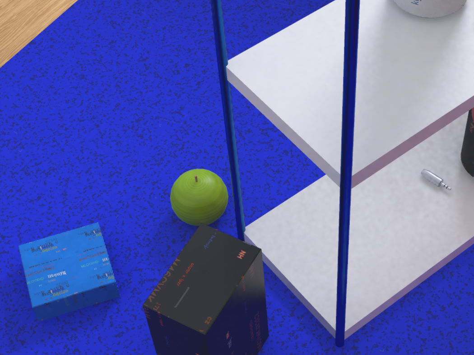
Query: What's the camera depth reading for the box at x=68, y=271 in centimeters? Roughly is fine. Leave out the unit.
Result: 102
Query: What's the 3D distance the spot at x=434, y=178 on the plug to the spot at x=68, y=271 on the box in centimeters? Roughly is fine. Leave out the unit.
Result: 42
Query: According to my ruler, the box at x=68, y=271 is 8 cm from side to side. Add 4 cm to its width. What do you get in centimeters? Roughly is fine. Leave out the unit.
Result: 12
